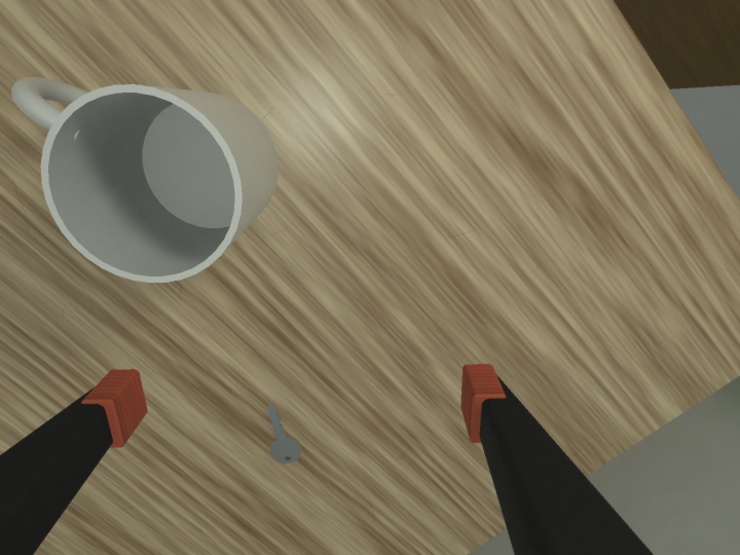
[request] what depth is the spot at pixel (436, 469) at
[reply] The camera is 374 millimetres from the spot at pixel (436, 469).
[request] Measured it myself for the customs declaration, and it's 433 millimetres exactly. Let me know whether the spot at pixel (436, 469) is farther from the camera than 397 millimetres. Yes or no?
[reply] yes
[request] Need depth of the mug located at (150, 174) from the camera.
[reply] 340 millimetres.
